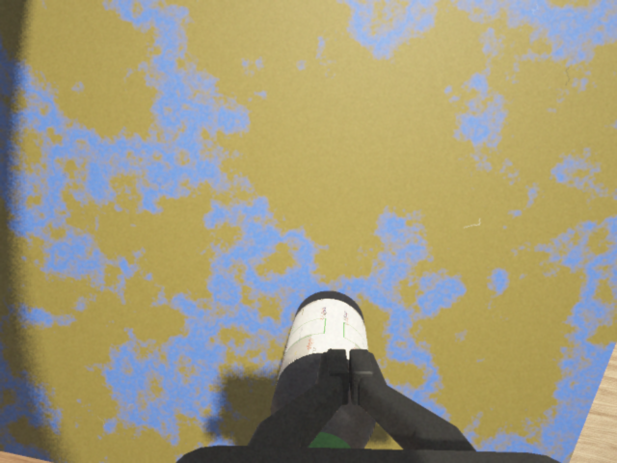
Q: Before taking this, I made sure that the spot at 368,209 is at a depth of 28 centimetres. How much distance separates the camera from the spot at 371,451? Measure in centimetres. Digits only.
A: 8.2
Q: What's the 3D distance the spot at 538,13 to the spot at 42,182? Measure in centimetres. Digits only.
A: 36.9
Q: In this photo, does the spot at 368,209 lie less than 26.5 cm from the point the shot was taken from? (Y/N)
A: N
